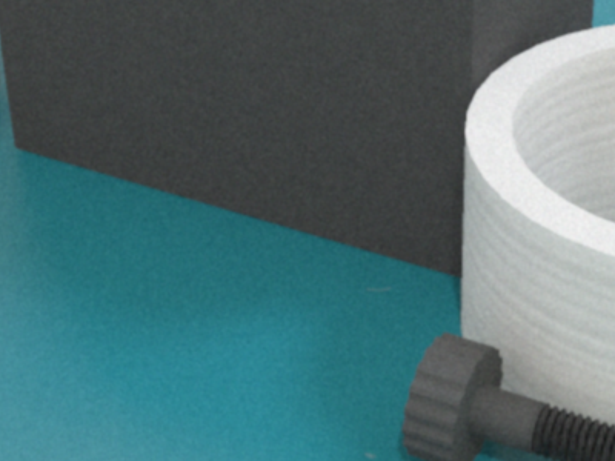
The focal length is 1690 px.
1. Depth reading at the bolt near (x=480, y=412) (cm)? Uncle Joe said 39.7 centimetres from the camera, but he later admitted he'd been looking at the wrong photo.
around 31.1 centimetres
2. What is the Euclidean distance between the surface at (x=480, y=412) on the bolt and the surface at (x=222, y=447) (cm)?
around 5.2 centimetres
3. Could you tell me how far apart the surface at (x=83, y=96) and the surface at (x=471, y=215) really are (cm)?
around 11.3 centimetres
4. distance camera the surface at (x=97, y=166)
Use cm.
around 40.8 centimetres
